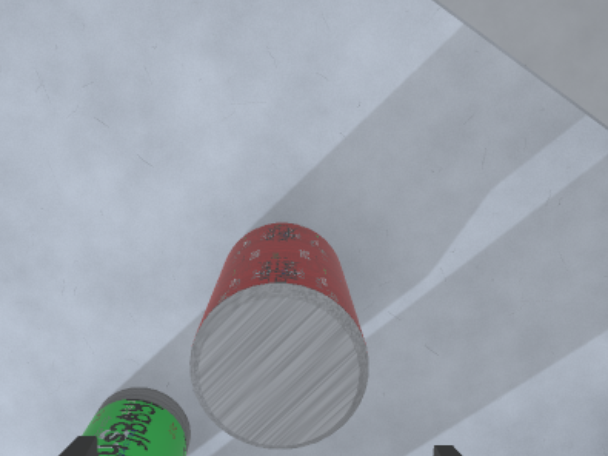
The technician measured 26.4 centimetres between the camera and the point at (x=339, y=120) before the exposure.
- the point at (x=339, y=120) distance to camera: 26.4 centimetres.
